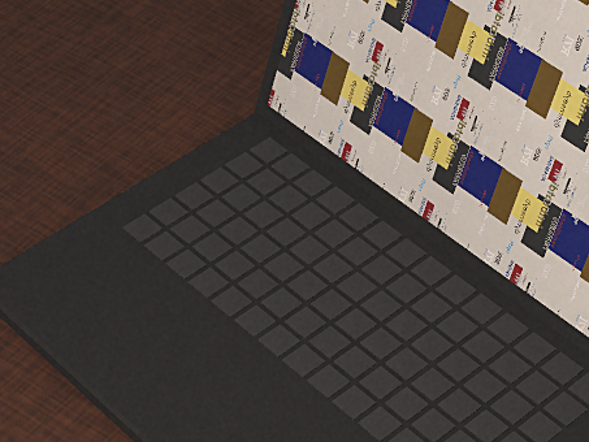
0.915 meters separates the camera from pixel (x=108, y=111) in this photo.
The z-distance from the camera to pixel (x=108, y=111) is 0.915 meters.
